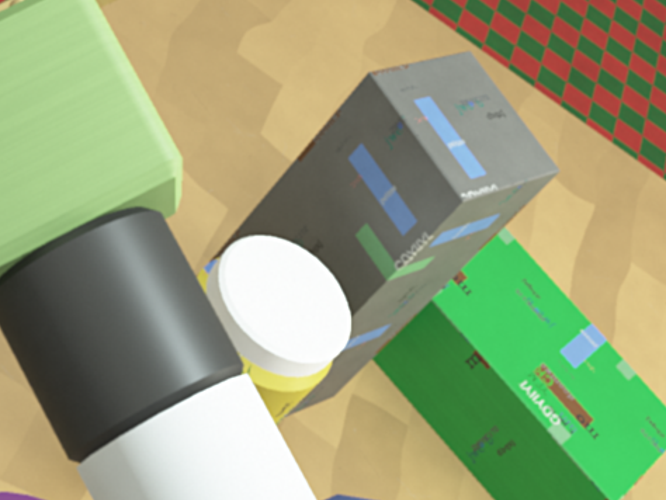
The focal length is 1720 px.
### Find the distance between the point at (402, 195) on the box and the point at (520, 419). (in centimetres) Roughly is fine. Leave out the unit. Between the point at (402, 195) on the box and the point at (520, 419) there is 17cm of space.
17

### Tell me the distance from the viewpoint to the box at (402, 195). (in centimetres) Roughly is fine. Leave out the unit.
65

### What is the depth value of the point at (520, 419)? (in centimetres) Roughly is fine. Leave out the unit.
77

